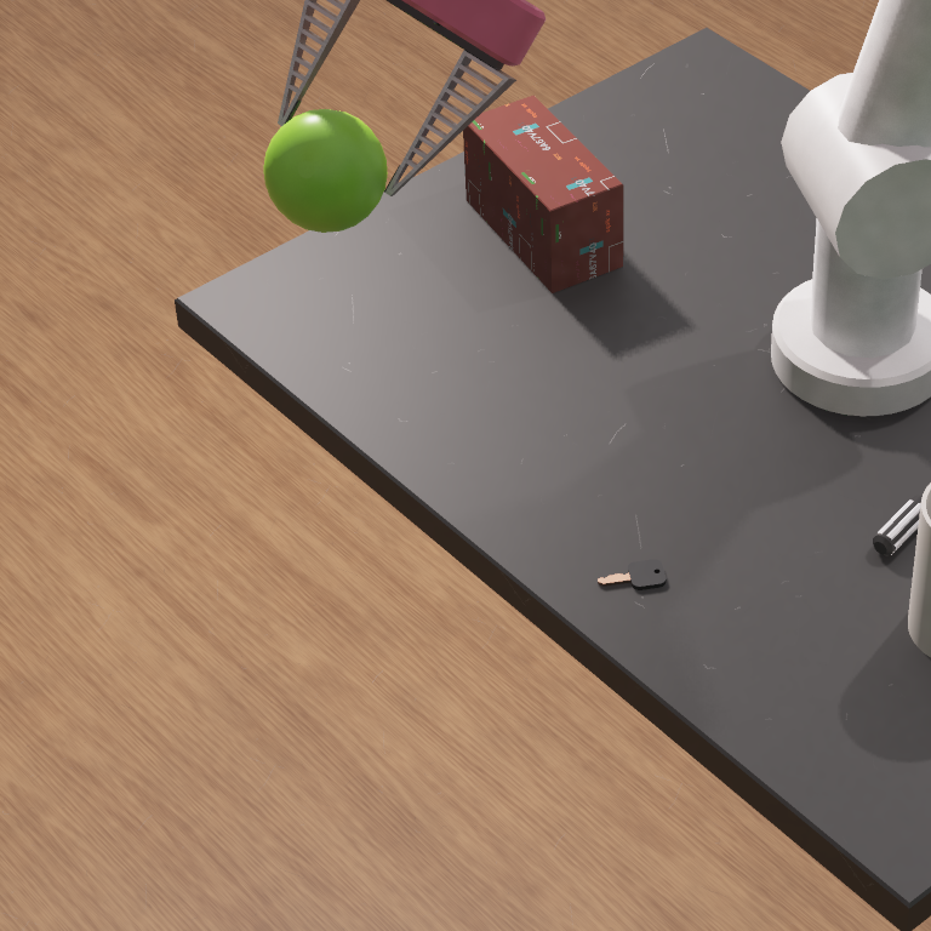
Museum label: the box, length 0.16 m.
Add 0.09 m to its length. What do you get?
0.25 m
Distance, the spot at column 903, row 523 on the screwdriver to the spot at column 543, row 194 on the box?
Around 0.39 m
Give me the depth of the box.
Around 1.97 m
